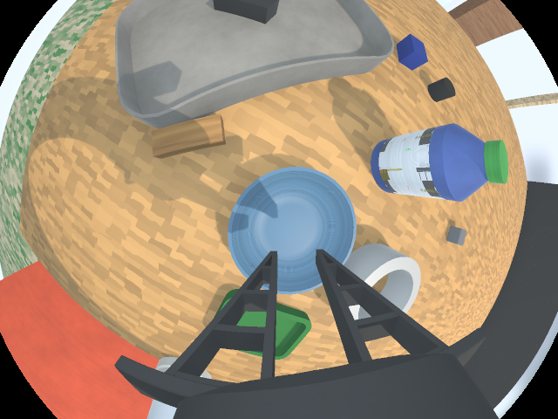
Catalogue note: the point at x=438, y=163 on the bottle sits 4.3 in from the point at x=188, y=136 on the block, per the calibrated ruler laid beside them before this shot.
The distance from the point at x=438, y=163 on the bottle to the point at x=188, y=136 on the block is 4.3 in.
